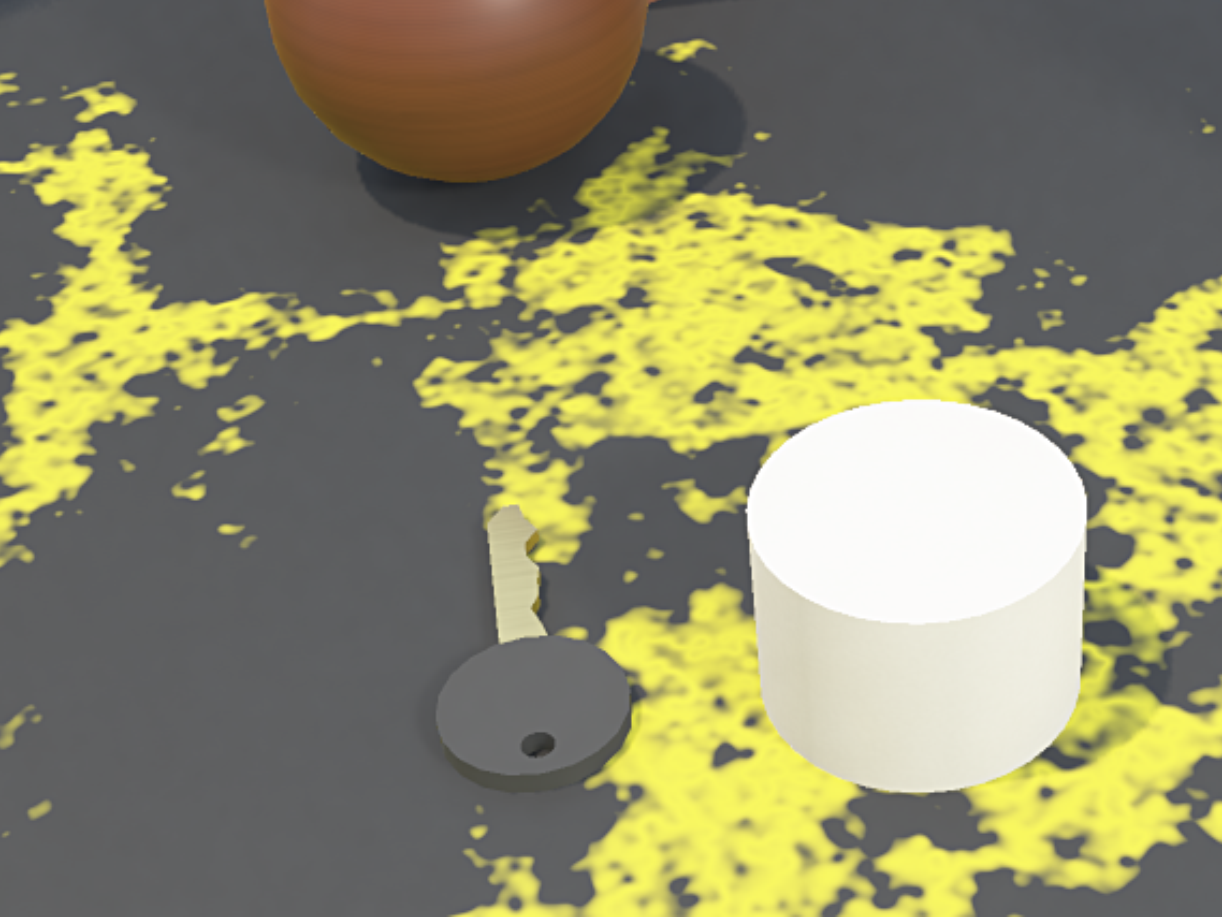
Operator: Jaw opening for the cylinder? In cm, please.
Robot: 3.6 cm
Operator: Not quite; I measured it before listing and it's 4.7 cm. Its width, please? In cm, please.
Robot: 4.7 cm
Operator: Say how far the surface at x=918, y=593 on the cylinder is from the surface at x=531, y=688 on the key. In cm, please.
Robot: 6.8 cm
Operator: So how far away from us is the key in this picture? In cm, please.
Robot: 36.2 cm
